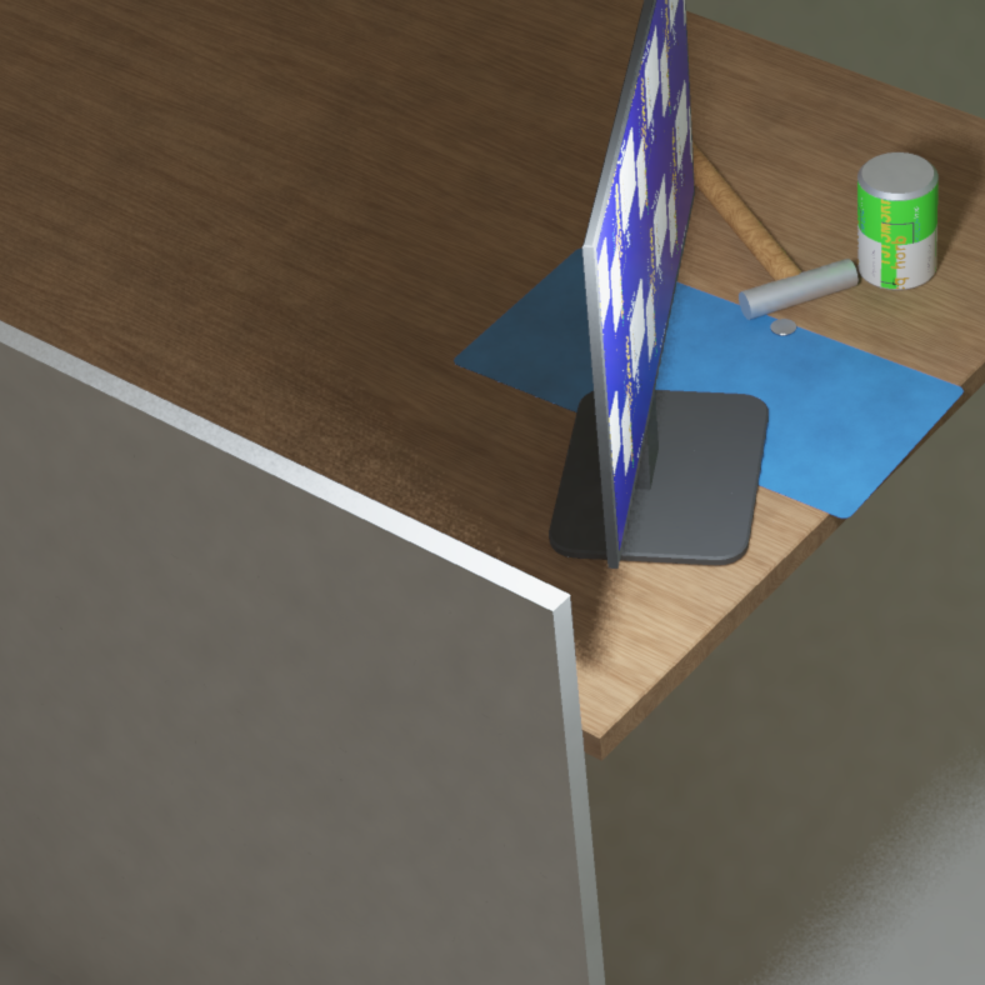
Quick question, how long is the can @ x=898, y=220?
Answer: Approximately 13 cm
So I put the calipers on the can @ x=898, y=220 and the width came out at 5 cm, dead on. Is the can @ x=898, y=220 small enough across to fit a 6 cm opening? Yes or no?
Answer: Yes
